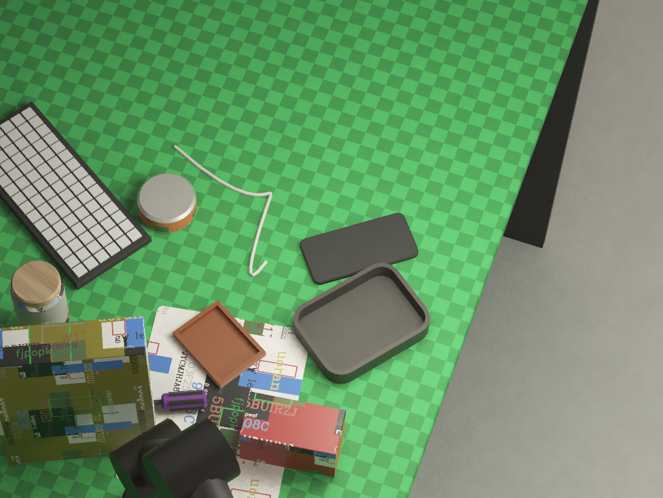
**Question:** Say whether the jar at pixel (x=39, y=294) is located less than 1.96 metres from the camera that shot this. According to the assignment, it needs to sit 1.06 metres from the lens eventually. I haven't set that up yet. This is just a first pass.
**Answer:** nope

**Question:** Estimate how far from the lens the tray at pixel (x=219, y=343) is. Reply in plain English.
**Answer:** I'd estimate 2.77 metres.

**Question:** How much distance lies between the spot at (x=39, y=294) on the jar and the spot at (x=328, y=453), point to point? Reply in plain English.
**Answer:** My estimate is 0.44 metres.

